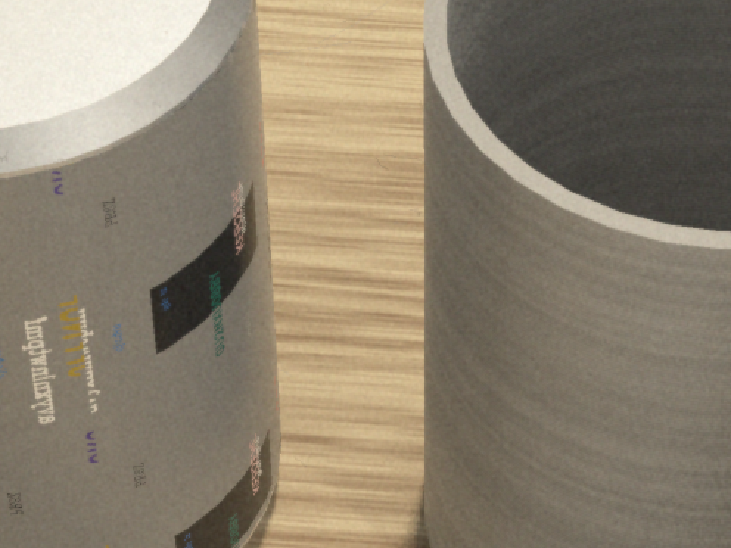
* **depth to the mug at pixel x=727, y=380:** 39.7 cm
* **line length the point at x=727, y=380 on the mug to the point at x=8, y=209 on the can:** 9.6 cm
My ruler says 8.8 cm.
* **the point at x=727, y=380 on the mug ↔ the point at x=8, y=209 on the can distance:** 8.8 cm
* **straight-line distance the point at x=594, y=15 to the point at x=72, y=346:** 8.8 cm
